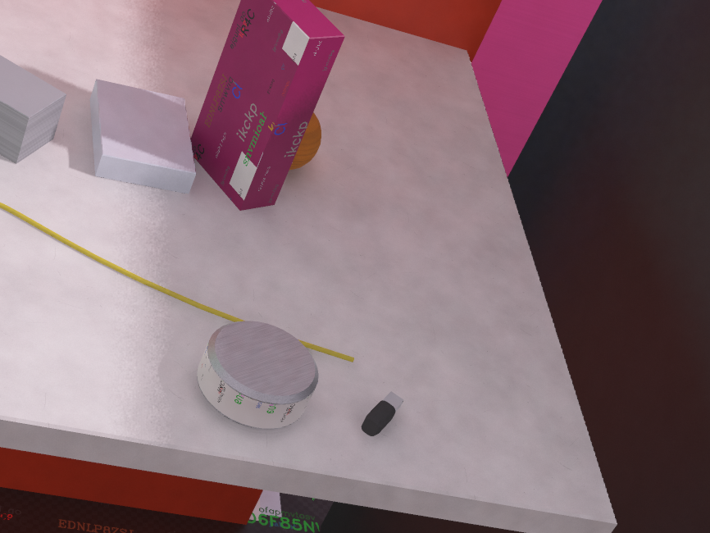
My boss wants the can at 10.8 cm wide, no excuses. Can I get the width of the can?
8.2 cm

